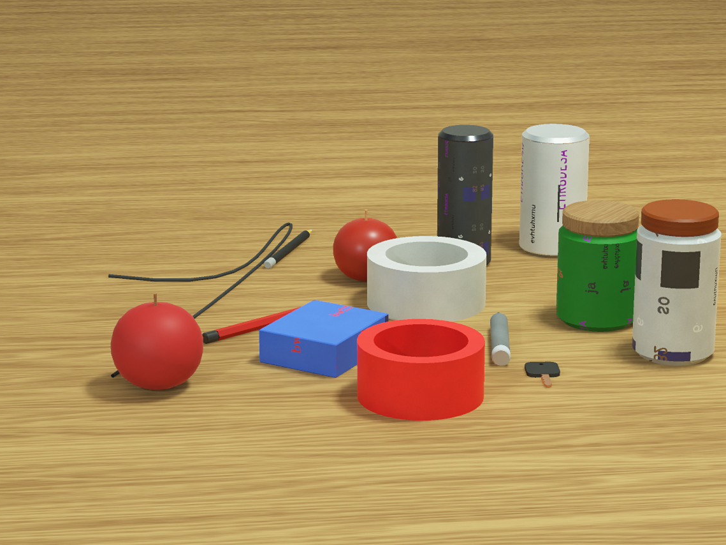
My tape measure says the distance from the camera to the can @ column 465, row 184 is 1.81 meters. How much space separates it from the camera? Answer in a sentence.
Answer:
It's 1.81 meters away.
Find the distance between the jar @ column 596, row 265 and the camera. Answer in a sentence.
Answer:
The depth is 1.65 meters.
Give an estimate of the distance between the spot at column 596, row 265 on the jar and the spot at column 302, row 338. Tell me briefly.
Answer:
Straight line: 0.27 meters.
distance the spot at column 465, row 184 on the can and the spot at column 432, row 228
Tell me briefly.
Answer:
0.17 meters
